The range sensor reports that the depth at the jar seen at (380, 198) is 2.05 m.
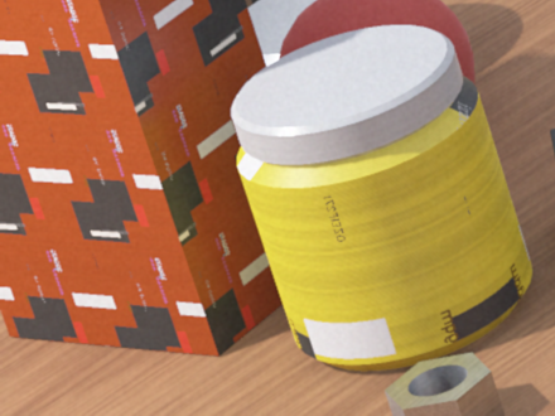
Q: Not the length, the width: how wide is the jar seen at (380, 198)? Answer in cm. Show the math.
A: Distance = 205.0 cm (from the question)
Opposite edges: (261, 238), (498, 159)
Size in the image = √((498 - 261)² + (238 - 159)²) = 250 px
Focal length ≈ 4770 px
True size = distance · size in the image / focal length = 205.0 · 250 / 4770 = 10.7 cm
